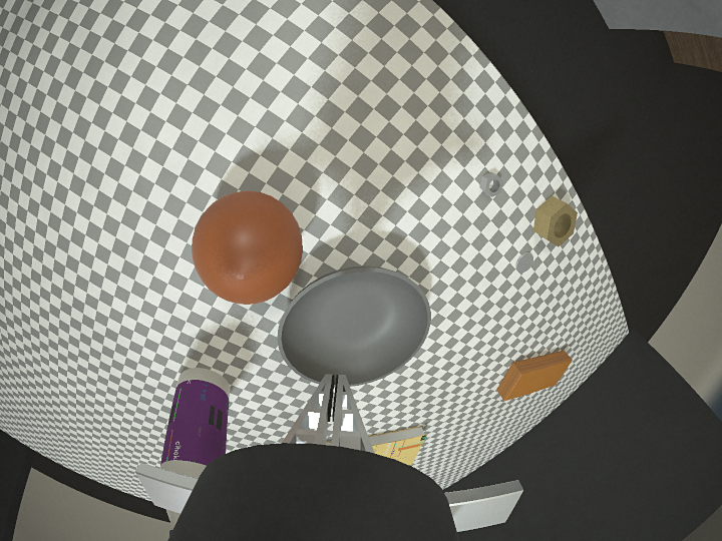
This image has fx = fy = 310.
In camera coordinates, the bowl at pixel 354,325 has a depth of 26 cm.
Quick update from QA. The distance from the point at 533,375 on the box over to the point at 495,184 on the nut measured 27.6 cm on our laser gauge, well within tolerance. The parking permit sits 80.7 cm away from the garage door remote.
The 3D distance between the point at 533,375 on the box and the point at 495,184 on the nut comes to 27.6 cm.
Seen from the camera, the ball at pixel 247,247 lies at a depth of 14.3 cm.
